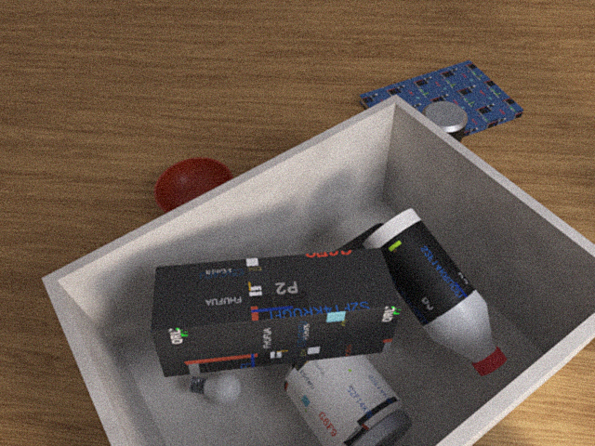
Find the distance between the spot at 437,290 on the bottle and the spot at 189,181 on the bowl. About 39.2cm apart.
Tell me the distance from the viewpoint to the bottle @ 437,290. Roughly 45.4cm from the viewpoint.
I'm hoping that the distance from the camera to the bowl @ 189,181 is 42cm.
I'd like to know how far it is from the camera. It's 69.4cm away.
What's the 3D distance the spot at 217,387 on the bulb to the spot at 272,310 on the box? That's roughly 14.6cm.
